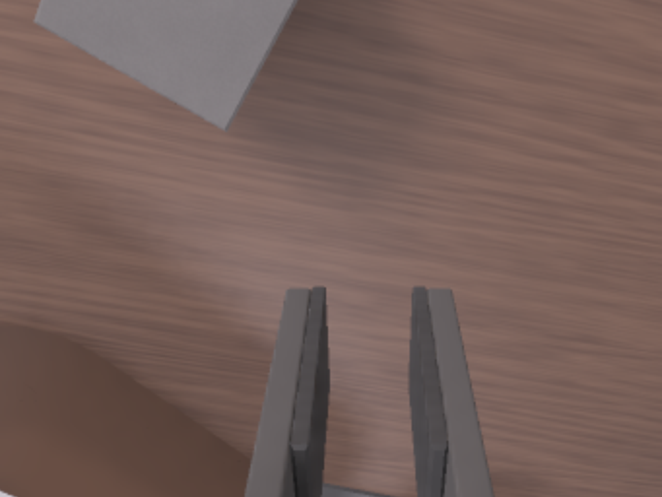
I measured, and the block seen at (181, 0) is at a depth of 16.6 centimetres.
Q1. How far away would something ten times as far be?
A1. 166 centimetres.

